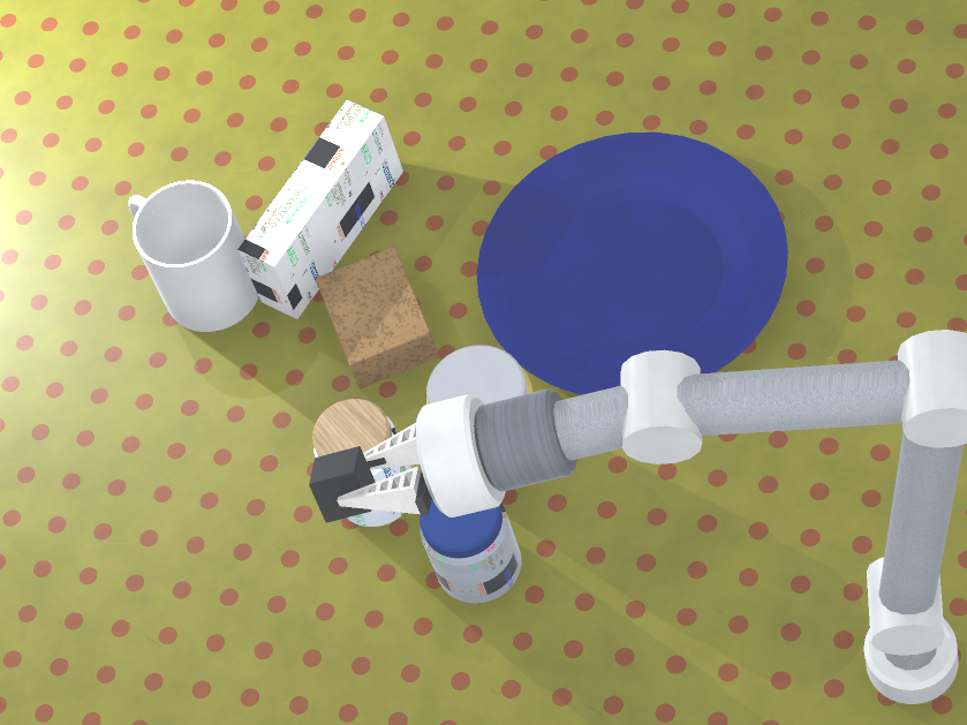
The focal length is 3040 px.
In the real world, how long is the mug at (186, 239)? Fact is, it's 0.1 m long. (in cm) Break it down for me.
True size = 10.0 cm (your figure)
No estimate is needed, so the answer is 10.0 cm.
